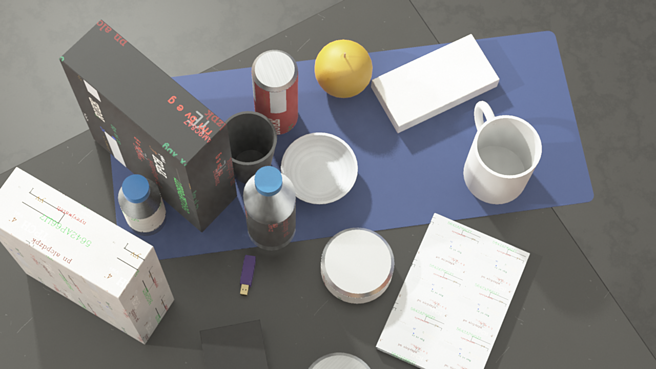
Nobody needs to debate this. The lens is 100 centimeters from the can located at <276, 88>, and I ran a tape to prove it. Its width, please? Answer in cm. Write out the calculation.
Distance = 100.0 cm (as stated)
Edges: (253, 92), (298, 92)
Apparent size = 298 − 253 = 45 px
Focal length ≈ 1150 px
Actual size = distance × apparent size / focal length = 100.0 × 45 / 1150 = 3.9 cm
